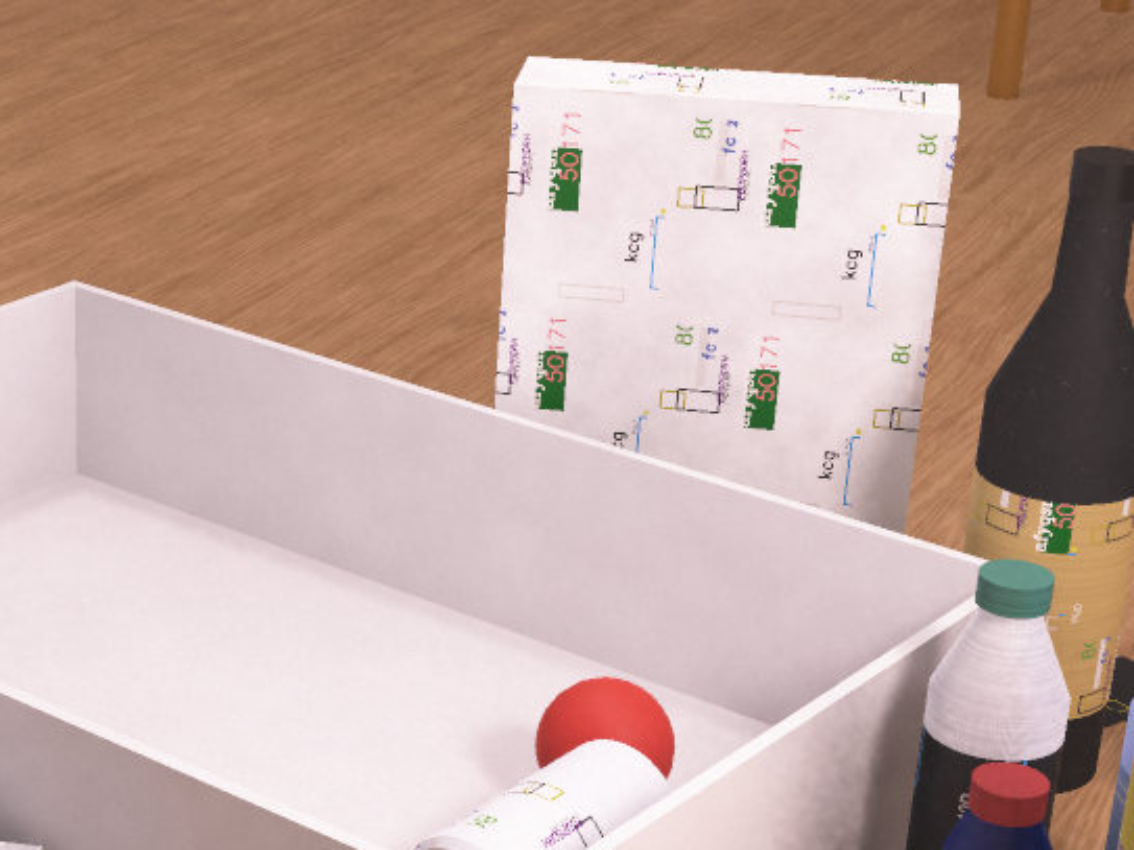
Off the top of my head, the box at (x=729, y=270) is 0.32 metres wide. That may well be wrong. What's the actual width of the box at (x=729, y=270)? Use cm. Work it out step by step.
Depth ~ 140.8 cm
Edges: (505, 253), (931, 309)
Span in pixels = sqrt((931 - 505)**2 + (309 - 253)**2) = 430 px
Focal length ~ 2810 px
Actual span = depth * span in pixels / focal length = 140.8 * 430 / 2810 = 21.5 cm
